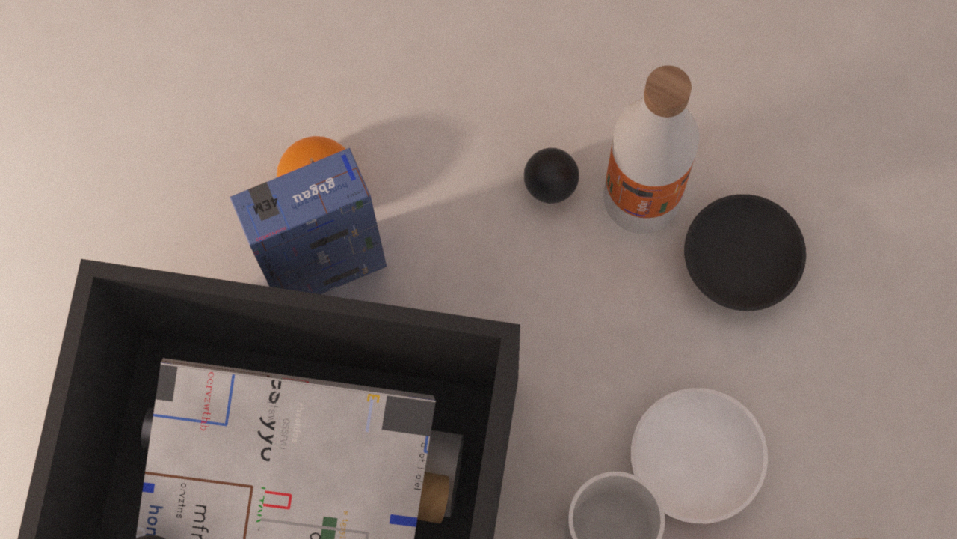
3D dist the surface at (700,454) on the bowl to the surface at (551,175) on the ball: 0.24 m
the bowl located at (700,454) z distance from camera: 1.33 m
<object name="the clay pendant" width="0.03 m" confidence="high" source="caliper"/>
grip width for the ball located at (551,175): 0.04 m
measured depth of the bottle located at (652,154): 1.23 m
